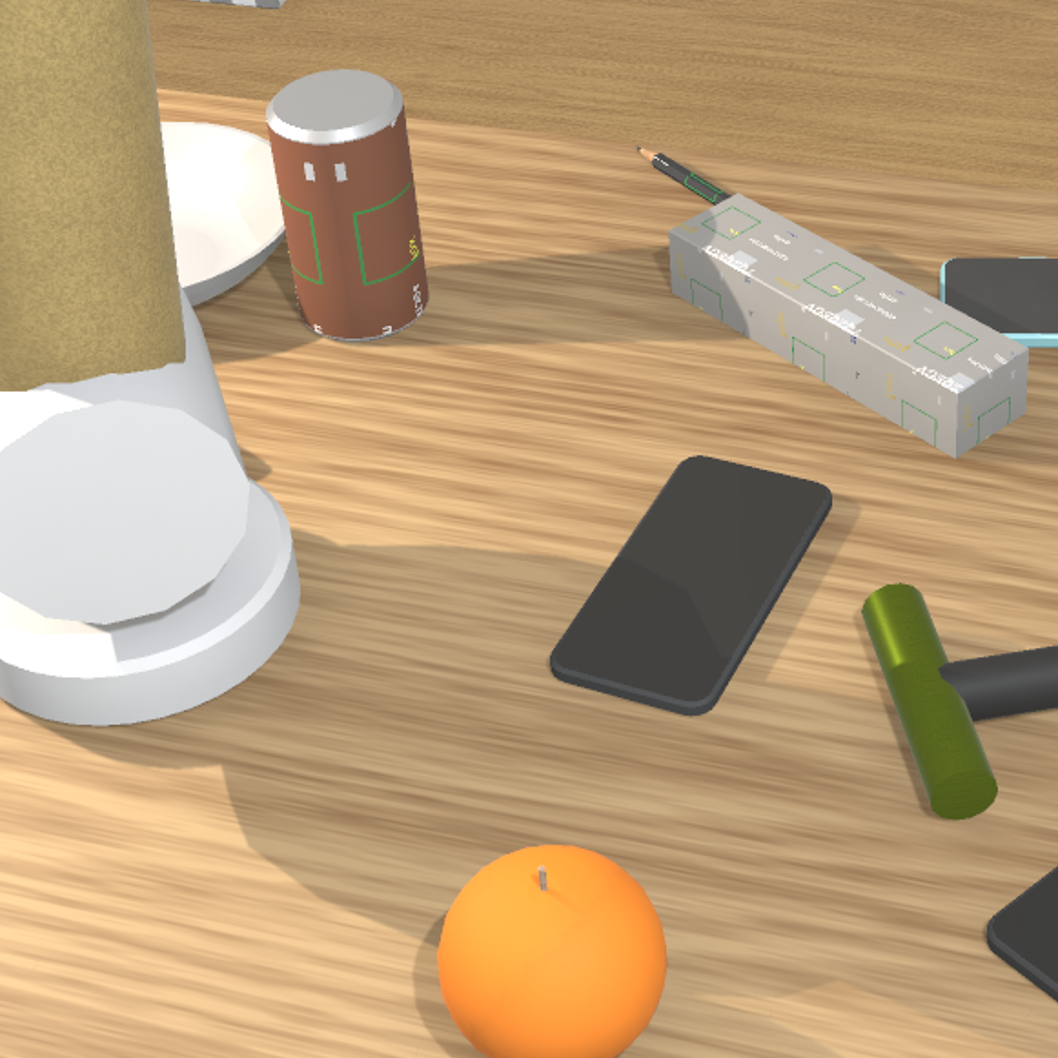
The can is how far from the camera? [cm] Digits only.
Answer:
115.2
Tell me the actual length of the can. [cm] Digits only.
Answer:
13.2
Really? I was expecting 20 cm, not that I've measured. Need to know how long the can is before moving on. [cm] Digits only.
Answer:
13.2
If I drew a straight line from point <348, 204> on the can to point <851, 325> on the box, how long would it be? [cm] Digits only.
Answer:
24.6
